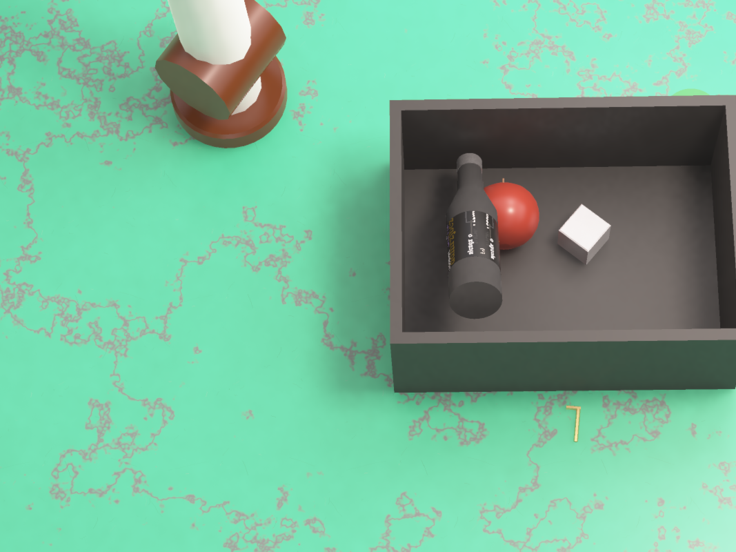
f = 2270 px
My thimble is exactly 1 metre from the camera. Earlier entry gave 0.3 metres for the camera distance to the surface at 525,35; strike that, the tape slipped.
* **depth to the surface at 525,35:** 2.8 metres
